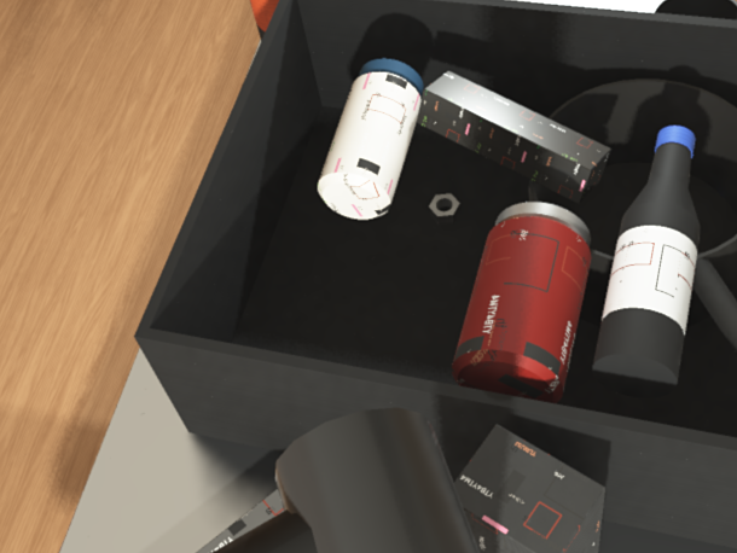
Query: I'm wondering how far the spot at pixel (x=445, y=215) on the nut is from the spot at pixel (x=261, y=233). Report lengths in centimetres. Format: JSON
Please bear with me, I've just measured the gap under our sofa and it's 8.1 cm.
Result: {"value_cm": 17.7}
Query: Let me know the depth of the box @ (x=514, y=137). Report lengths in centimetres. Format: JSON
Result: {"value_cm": 96.5}
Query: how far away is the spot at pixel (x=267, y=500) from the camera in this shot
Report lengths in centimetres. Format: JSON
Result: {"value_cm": 94.6}
